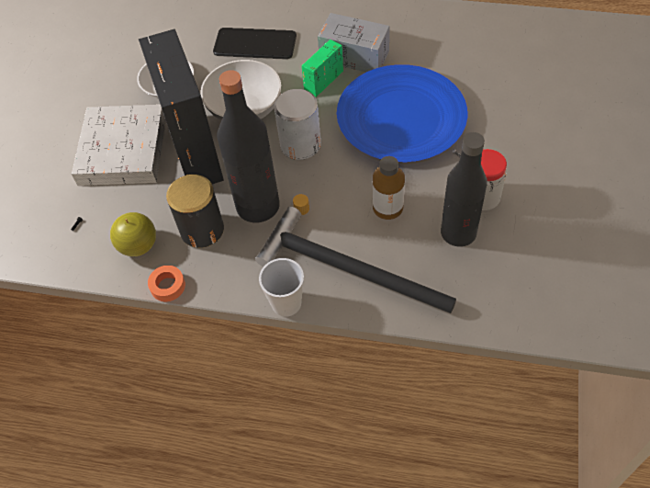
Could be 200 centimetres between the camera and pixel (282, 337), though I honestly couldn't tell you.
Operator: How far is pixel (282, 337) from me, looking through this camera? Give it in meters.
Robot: 2.05
